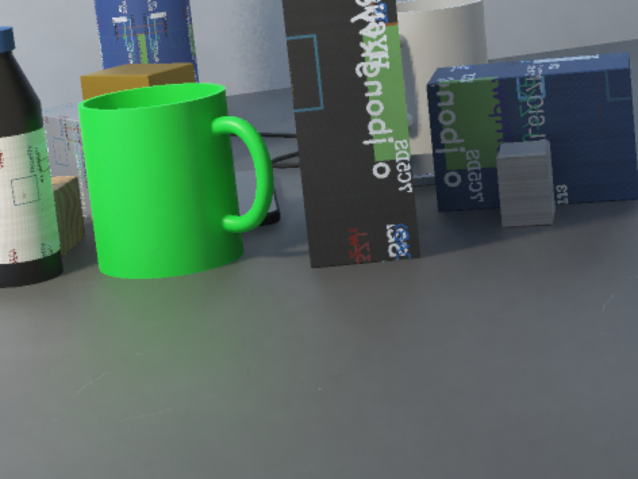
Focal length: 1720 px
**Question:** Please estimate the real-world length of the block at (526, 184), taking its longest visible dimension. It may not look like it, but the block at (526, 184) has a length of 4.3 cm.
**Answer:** 4.3 cm

